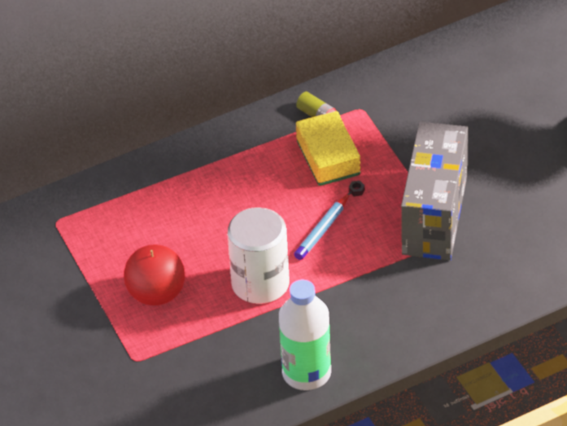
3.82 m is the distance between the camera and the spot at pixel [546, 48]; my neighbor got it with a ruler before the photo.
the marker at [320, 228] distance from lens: 3.58 m
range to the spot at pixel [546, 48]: 3.82 m
